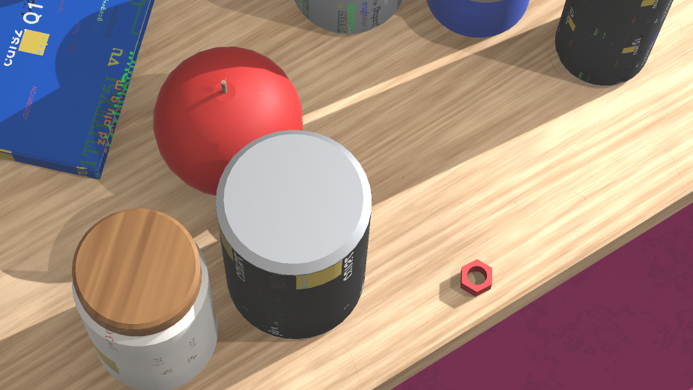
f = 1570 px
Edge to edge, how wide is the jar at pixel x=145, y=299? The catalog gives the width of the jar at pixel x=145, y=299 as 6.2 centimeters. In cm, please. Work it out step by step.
Real size = 6.2 cm (as stated)
So the width is 6.2 cm.
